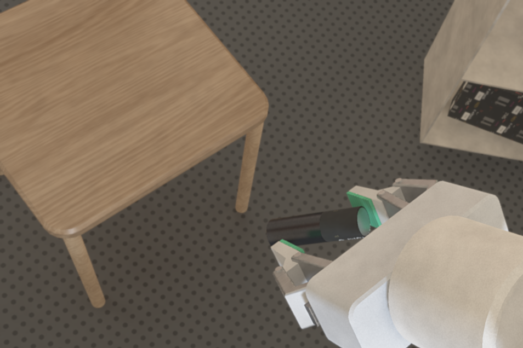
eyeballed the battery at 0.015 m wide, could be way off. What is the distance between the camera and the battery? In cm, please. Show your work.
Real size: about 2.0 cm
Opposite edges: (316, 212), (320, 242)
Size in the image = sqrt((320 - 316)^2 + (242 - 212)^2) = 30 px
Focal length: about 740 px
Depth = focal length * real size / size in the image = 740 * 2.0 / 30 = 49.3 cm
